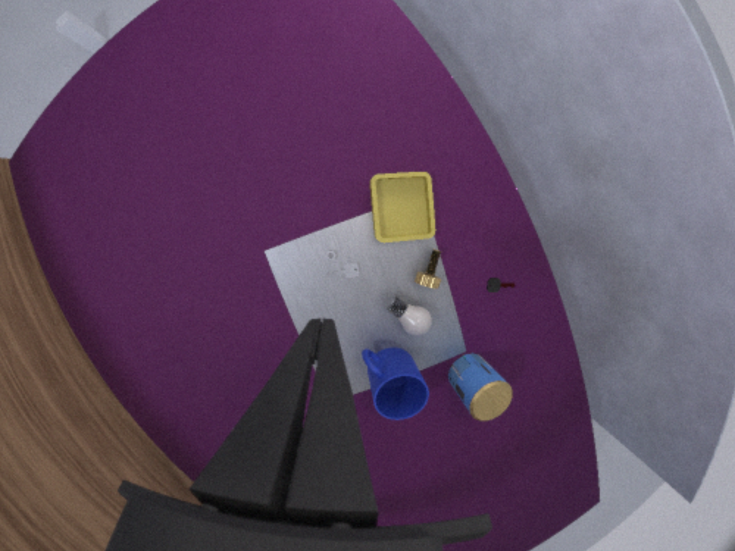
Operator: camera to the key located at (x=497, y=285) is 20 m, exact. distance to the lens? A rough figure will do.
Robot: It looks closer to 20 inches, so I'd double-check that 20 m.
